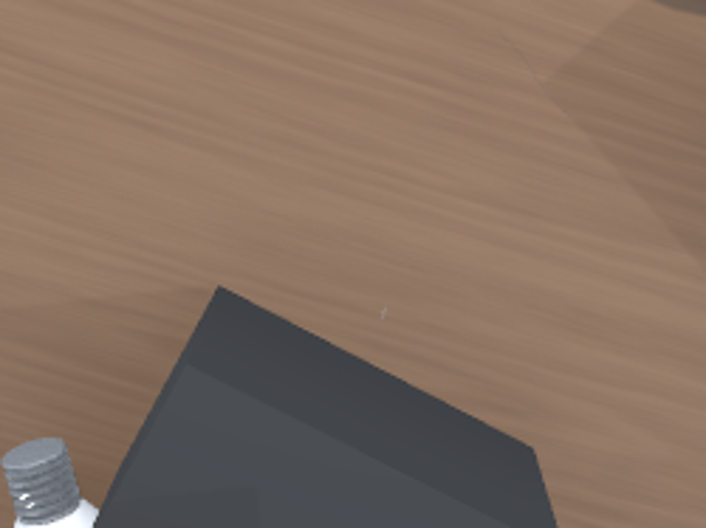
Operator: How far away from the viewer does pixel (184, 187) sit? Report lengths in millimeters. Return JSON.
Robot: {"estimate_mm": 250}
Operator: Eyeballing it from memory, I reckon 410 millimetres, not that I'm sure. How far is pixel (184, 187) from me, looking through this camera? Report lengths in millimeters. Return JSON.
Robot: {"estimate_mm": 250}
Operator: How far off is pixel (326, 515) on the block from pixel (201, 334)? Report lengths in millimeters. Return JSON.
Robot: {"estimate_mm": 42}
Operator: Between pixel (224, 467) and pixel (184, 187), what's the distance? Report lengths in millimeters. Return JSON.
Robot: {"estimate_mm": 64}
